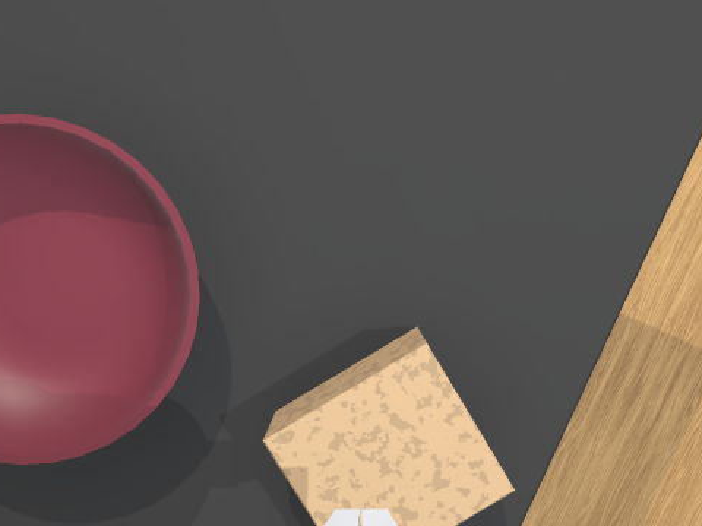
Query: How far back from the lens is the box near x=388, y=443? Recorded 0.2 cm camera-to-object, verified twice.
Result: Roughly 0.2 m. The 0.2 cm figure must have the wrong number or unit.
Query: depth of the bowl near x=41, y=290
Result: 0.23 m.
